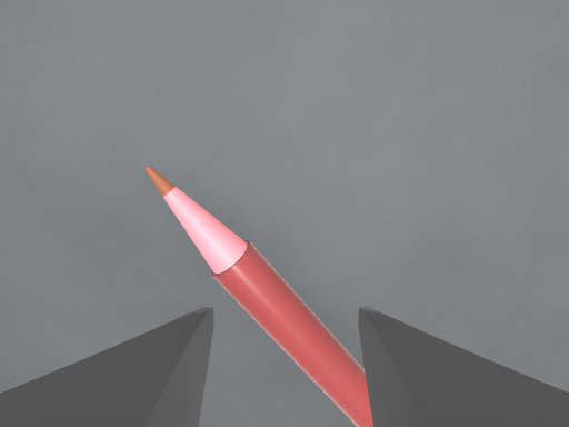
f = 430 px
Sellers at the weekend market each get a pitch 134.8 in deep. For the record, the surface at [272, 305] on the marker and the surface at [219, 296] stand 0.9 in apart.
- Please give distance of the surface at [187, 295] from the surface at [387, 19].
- 3.8 in.
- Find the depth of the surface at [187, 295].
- 5.3 in.
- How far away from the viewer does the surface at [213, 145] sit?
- 4.6 in.
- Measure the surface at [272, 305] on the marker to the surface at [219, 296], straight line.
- 0.9 in.
